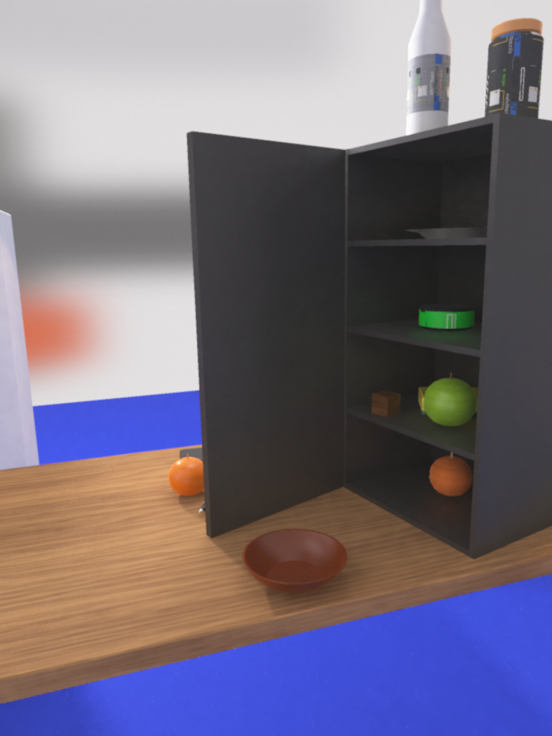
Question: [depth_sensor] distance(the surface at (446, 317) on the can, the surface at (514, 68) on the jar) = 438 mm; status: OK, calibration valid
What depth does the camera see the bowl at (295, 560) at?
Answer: That's 1009 mm.

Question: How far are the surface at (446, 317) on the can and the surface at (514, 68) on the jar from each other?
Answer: Using the given value, 438 mm.

